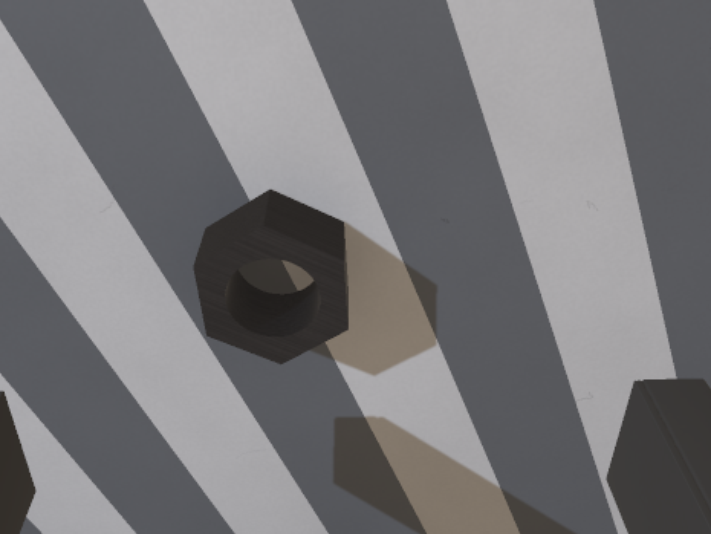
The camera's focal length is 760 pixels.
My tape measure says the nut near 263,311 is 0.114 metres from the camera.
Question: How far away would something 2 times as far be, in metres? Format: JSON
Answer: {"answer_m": 0.228}

